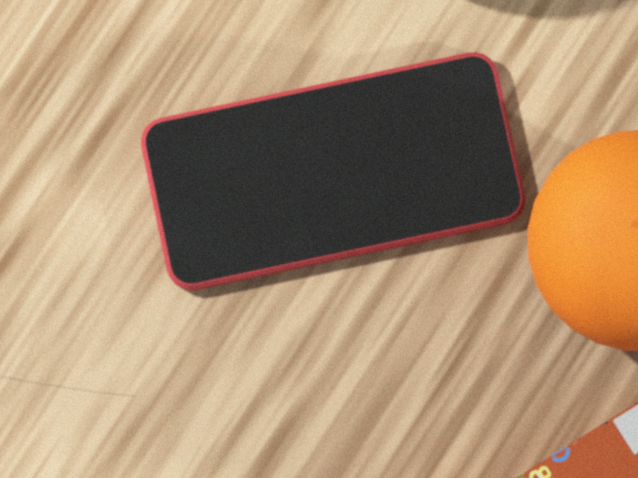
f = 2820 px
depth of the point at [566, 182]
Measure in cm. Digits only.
104
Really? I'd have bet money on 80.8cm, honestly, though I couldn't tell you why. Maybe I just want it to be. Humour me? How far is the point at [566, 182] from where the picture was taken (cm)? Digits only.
104
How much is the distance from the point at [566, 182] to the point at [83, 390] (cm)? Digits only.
20.7
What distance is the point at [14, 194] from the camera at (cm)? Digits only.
110.6
